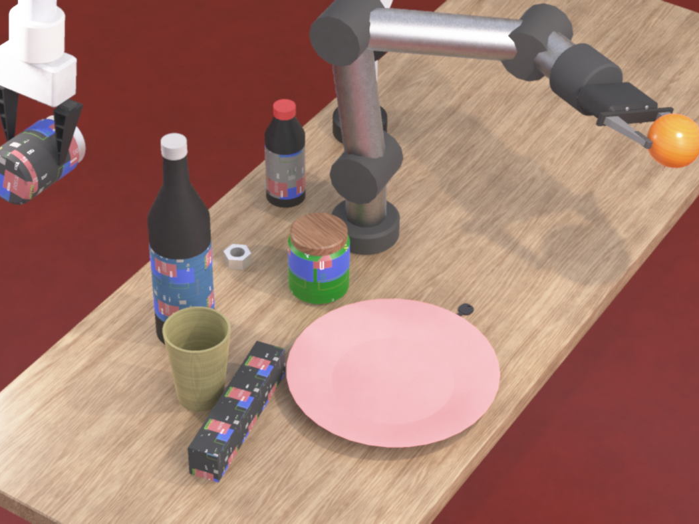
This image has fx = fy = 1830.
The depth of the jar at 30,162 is 2.38 m.
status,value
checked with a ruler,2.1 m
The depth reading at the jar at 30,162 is 2.1 m.
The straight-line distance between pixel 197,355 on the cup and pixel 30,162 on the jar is 0.35 m.
